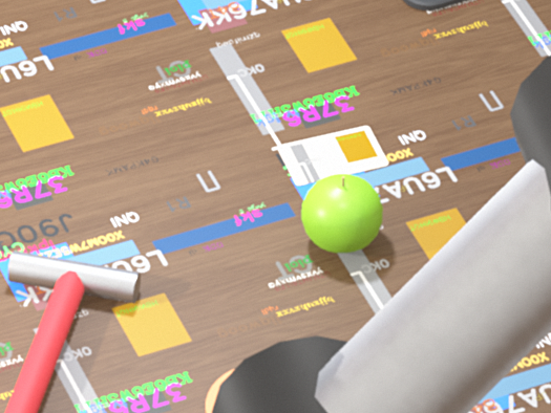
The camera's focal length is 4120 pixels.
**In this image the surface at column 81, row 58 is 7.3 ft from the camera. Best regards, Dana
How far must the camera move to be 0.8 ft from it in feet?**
Going by the figure you gave, it's 6.5 ft.

